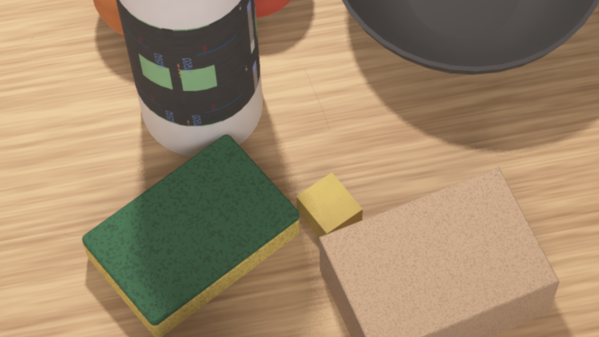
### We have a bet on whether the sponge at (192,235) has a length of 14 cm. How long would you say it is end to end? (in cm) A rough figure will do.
around 11 cm

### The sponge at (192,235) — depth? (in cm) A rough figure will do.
around 97 cm

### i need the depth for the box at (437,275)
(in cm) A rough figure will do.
around 94 cm

